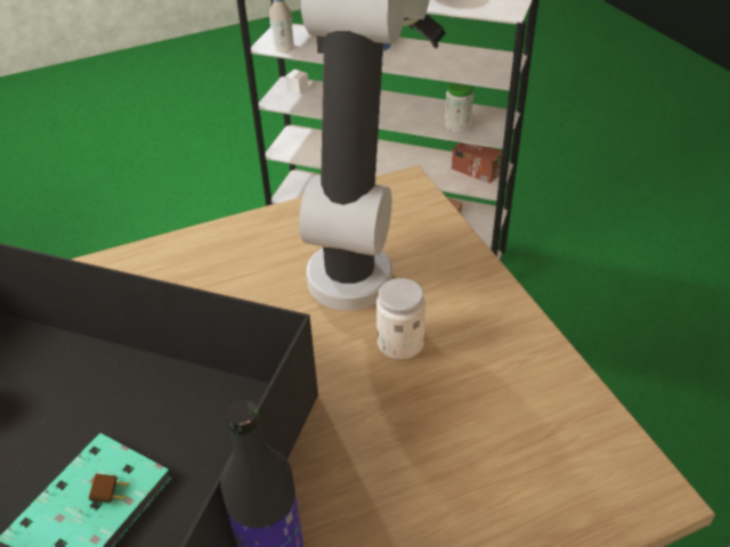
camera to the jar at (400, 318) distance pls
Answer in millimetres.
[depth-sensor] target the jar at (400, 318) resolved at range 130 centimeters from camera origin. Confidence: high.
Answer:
1300 mm
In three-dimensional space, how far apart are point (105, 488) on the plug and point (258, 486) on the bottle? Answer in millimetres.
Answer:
about 356 mm
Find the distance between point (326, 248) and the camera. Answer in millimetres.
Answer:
about 1433 mm
